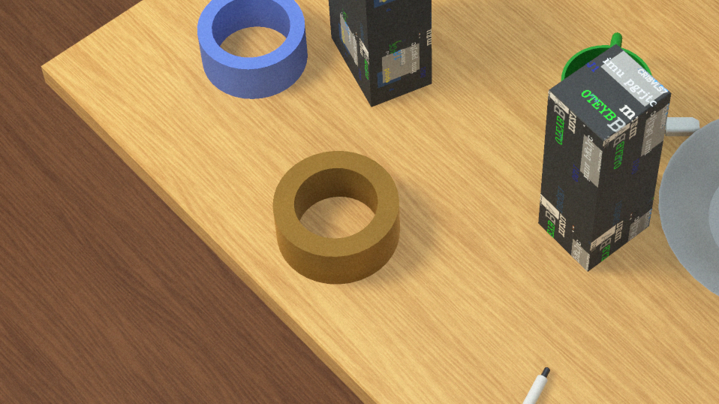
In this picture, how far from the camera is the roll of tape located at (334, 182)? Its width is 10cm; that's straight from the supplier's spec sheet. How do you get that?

Physical span = 10.0 cm (as stated)
Edge pixels: (274, 224), (399, 210)
Span in pixels = √((399 − 274)² + (224 − 210)²) = 126 px
Focal length ≈ 1870 px
Depth = focal length × physical span ÷ span in pixels = 1870 × 10.0 ÷ 126 = 148.4 cm
